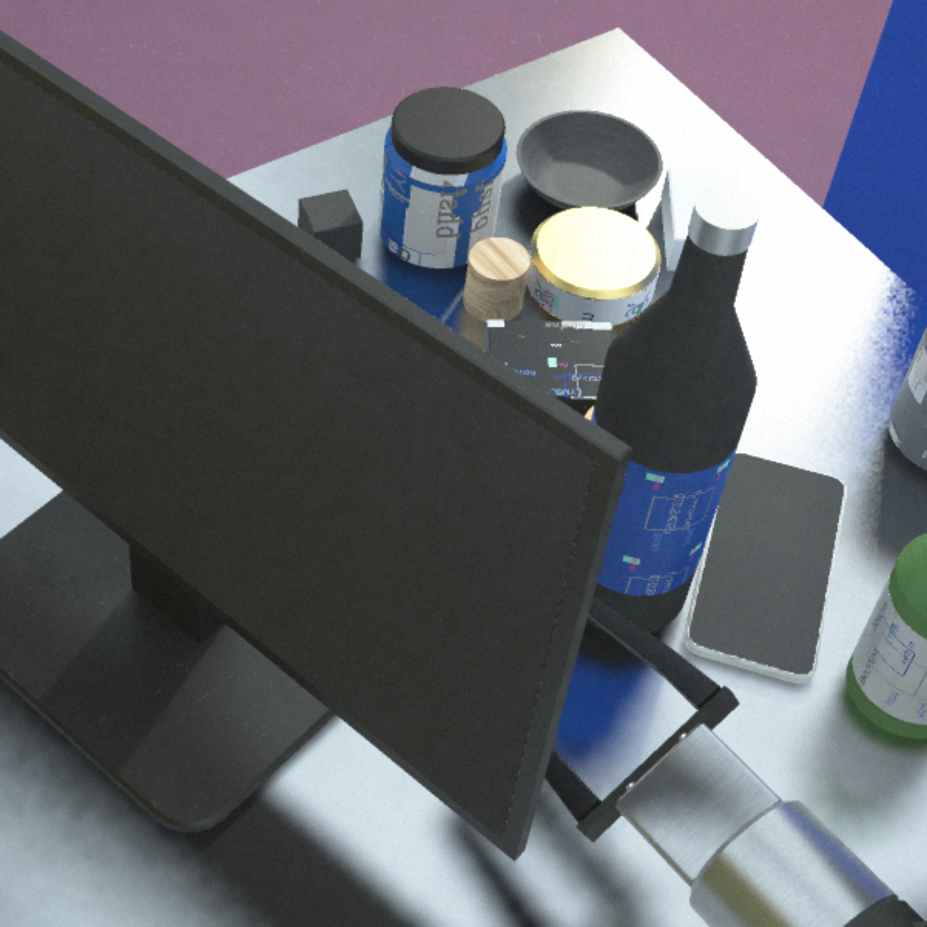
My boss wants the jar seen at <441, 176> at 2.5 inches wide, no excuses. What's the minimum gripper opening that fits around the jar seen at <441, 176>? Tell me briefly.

Around 3 inches, I'd say.

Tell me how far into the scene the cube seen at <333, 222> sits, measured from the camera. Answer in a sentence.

Its depth is about 47.8 inches.

